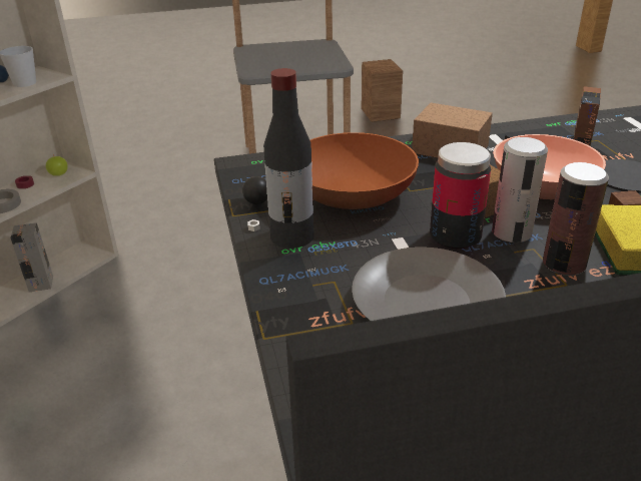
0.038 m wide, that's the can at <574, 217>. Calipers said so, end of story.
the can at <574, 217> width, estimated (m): 0.038
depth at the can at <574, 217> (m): 0.561
